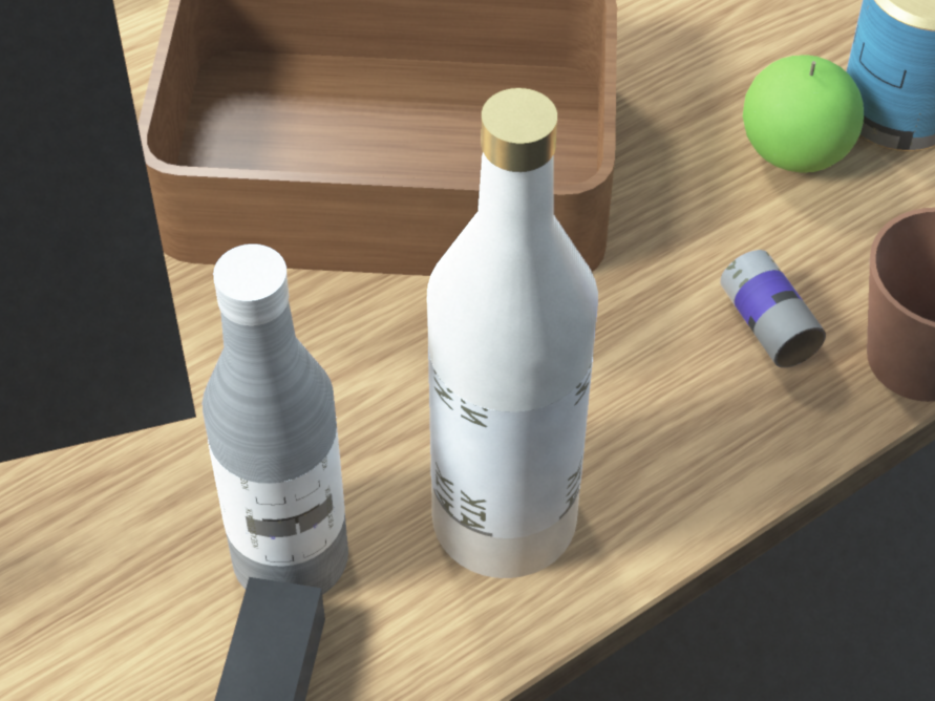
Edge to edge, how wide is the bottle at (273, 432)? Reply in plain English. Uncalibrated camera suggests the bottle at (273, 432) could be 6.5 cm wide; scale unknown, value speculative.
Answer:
Width-wise, the bottle at (273, 432) comes in at 5.8 cm.
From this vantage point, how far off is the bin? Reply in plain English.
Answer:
The distance from the camera to the bin is 111.9 cm.
